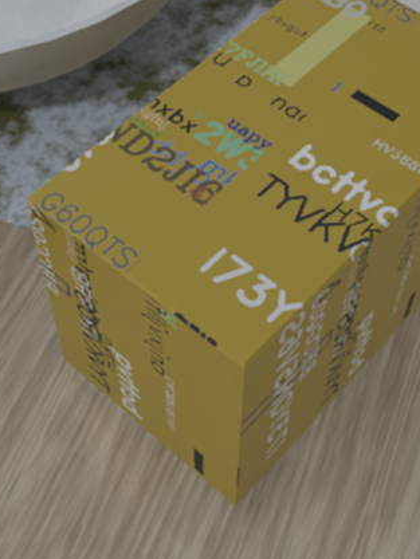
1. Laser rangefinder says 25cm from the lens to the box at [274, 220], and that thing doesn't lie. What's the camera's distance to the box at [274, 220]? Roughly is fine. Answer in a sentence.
That's 25cm.
